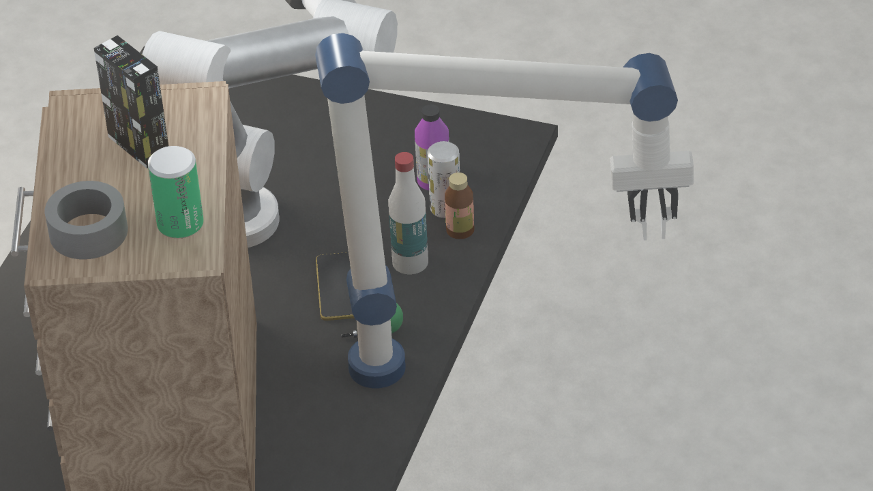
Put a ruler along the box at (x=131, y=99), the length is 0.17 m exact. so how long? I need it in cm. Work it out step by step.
Physical size ≈ 17.0 cm, as given
So the length is 17.0 cm.
